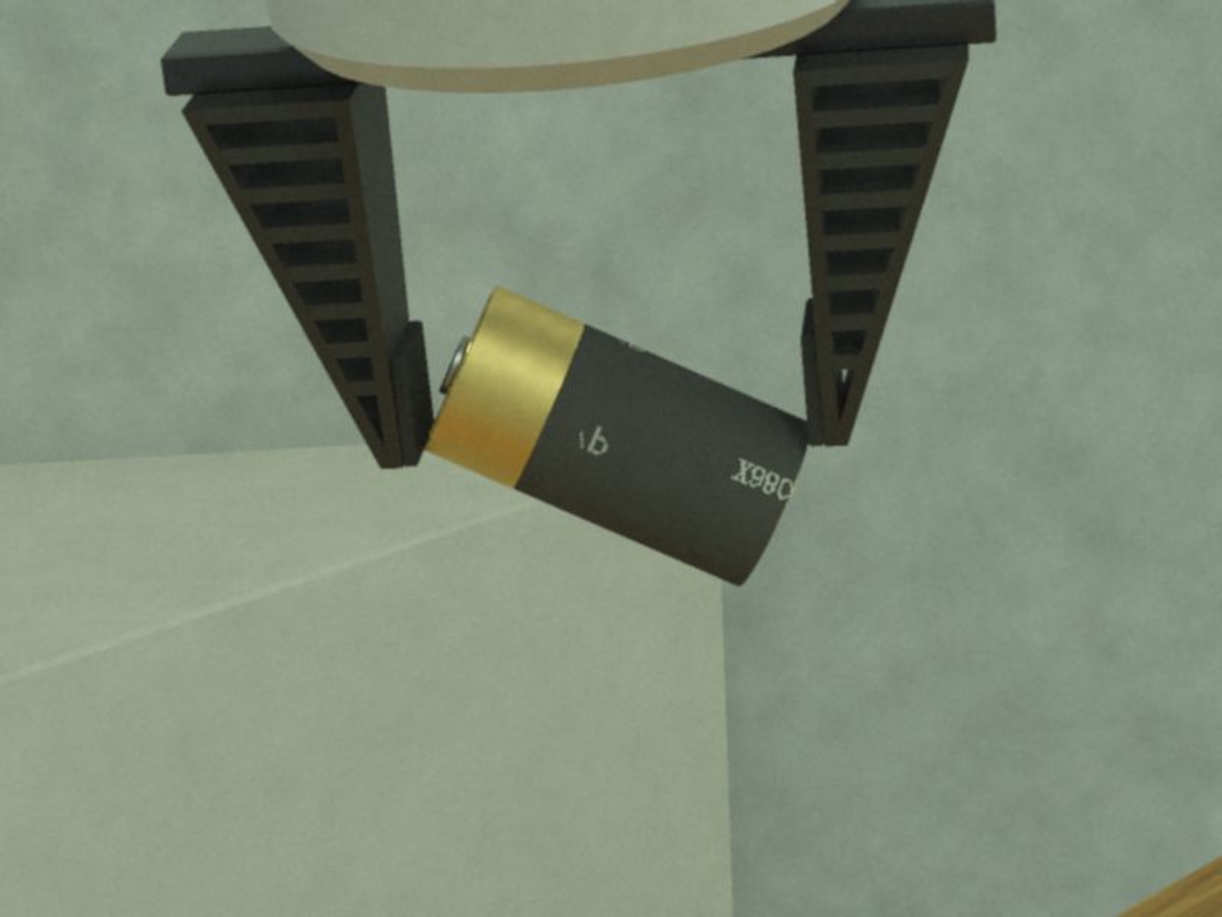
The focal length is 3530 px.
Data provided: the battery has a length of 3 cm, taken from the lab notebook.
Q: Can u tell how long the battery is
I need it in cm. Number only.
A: 3
